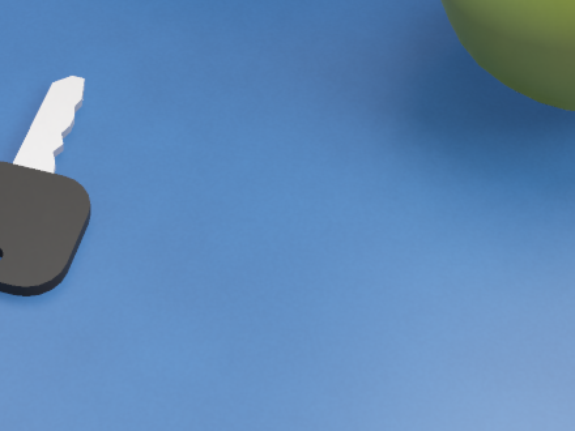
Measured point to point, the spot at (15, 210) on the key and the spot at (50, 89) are 3.2 cm apart.
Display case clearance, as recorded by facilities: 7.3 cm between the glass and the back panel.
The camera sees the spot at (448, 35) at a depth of 28.1 cm.
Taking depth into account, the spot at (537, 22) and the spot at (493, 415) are 6.9 cm apart.
